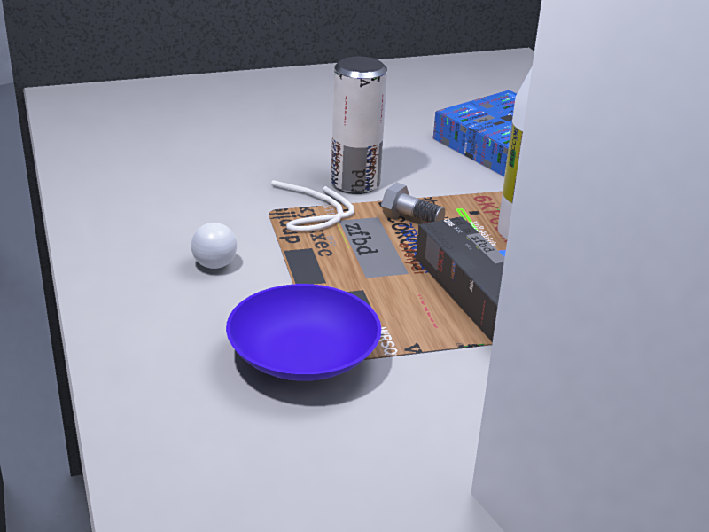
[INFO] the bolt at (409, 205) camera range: 38.8 inches
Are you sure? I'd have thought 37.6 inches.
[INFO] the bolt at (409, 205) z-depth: 38.8 inches
